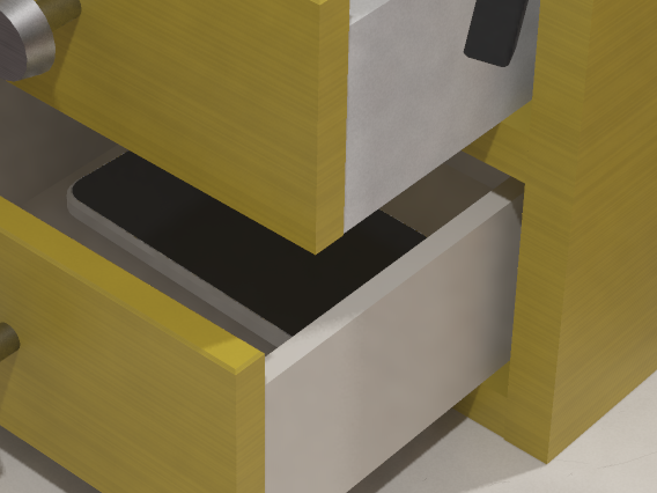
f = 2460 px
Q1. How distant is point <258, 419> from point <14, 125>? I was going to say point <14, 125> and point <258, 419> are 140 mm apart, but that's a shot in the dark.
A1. about 194 mm

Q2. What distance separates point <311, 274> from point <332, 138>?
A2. about 168 mm

